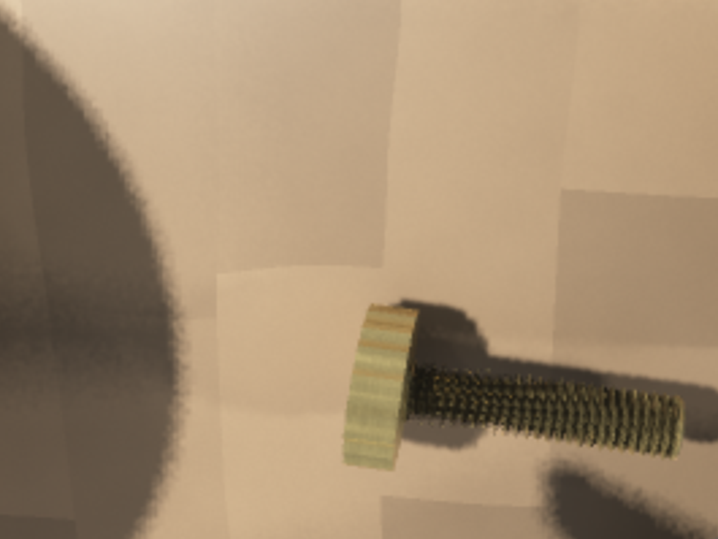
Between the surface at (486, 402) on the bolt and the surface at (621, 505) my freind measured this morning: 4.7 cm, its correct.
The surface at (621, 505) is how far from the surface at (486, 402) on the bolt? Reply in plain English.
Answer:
According to the information above, 4.7 cm.
